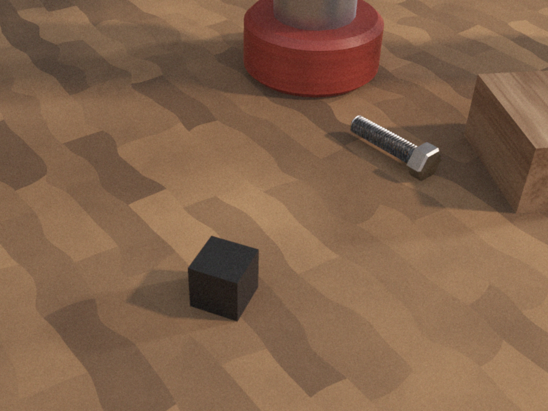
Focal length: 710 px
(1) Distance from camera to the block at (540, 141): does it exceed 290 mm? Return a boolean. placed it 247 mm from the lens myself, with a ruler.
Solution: False
